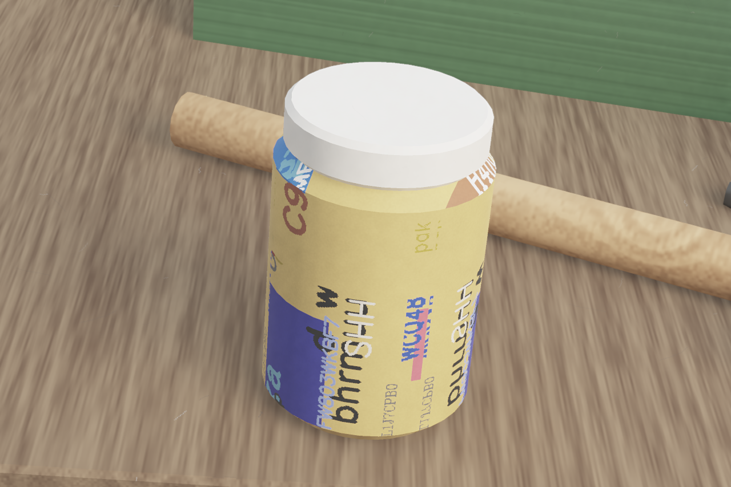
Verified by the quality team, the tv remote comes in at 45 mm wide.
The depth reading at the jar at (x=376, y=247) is 472 mm.
